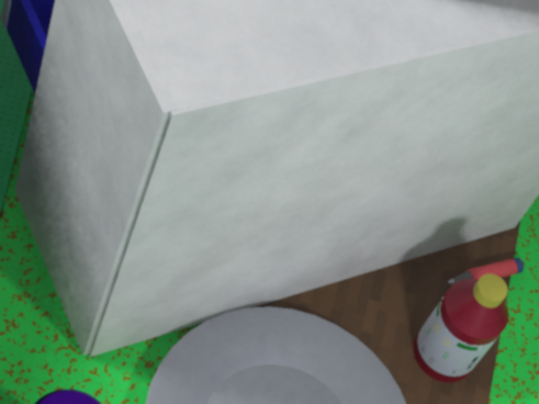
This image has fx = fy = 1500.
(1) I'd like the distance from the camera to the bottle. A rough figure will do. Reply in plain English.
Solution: Roughly 145 centimeters from the viewpoint.
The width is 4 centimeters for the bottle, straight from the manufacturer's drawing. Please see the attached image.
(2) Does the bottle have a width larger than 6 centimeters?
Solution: no
